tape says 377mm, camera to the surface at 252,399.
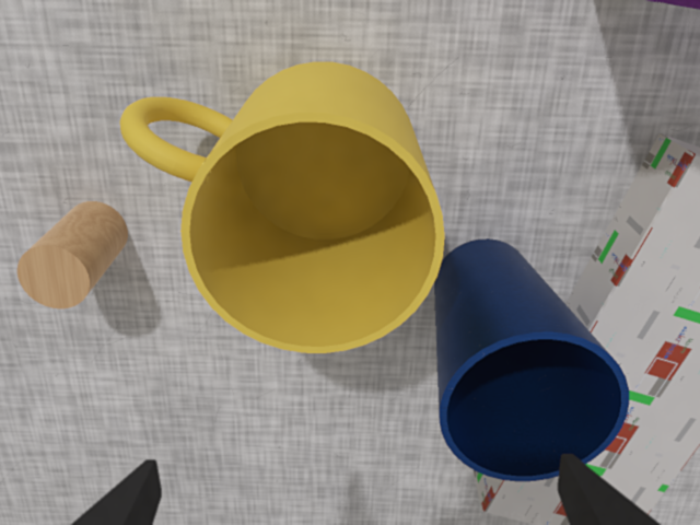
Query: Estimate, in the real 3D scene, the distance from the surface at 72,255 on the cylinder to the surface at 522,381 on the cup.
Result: 214mm.
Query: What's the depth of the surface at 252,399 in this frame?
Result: 377mm.
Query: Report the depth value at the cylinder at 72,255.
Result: 275mm.
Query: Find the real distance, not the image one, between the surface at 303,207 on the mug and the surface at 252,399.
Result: 129mm.
